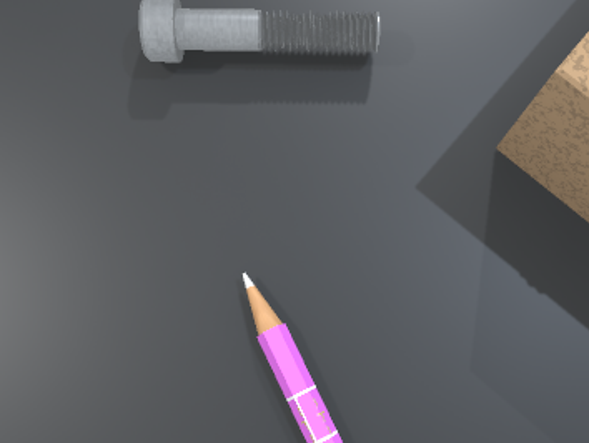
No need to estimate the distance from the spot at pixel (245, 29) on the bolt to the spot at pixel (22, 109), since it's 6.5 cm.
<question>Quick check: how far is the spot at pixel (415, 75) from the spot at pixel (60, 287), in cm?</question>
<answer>11.2</answer>
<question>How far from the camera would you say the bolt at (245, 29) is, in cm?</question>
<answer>18.6</answer>
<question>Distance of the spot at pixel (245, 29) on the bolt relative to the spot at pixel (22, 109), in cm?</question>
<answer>6.5</answer>
